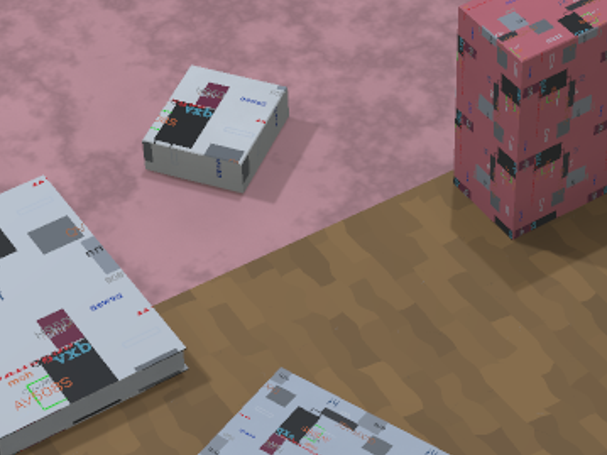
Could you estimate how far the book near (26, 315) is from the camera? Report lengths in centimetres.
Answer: 124 centimetres
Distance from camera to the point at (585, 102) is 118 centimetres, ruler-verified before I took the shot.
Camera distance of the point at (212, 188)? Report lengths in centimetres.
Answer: 126 centimetres
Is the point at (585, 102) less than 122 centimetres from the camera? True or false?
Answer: True
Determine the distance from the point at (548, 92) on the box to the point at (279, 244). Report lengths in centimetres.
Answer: 19 centimetres
